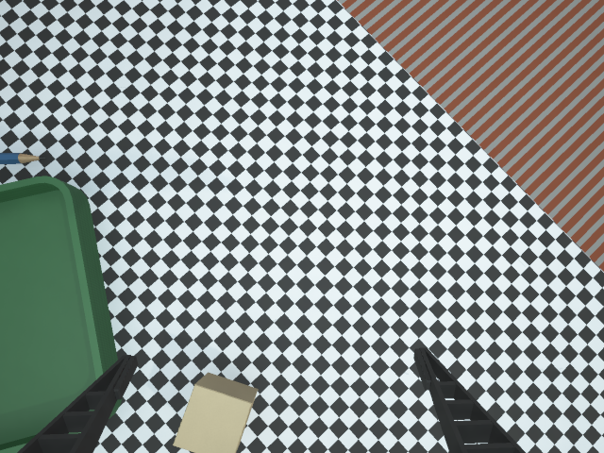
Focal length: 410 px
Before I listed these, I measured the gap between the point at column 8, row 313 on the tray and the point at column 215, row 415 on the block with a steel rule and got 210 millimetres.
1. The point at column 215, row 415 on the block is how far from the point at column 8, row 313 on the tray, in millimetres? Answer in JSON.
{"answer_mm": 210}
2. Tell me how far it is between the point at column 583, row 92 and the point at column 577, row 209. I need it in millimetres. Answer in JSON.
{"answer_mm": 478}
